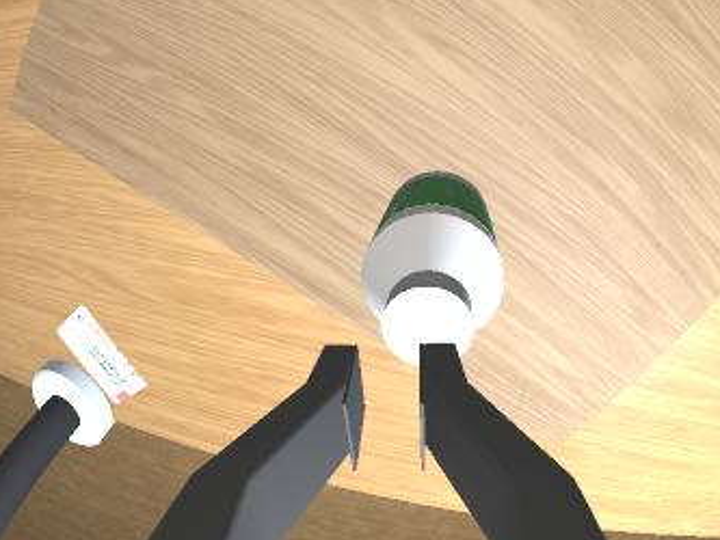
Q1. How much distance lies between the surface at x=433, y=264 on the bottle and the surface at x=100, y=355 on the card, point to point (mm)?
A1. Approximately 318 mm

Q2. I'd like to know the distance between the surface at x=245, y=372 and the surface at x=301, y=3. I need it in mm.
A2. Approximately 244 mm

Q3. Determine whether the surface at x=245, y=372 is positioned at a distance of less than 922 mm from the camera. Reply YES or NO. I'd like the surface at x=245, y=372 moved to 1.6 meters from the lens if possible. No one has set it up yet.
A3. YES

